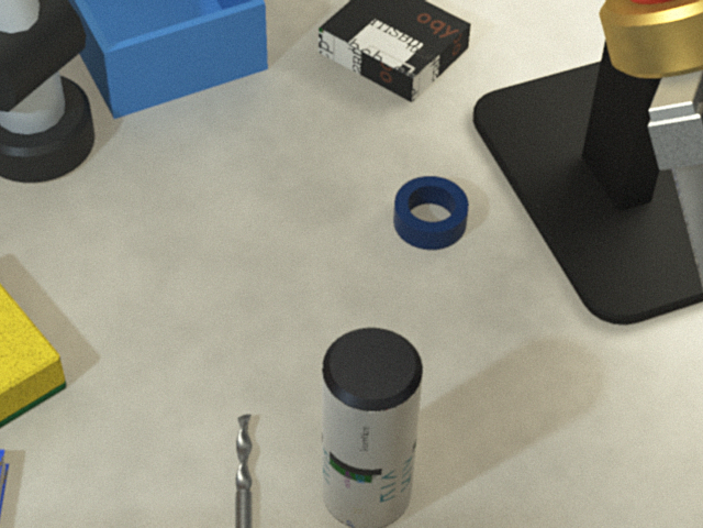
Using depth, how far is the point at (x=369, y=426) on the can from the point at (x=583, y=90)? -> Approximately 15.9 in.
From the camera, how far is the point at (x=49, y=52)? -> About 38 in from the camera.
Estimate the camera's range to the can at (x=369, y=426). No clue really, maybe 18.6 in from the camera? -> Approximately 30.6 in.
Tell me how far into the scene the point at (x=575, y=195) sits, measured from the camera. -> I'd say 40.2 in.
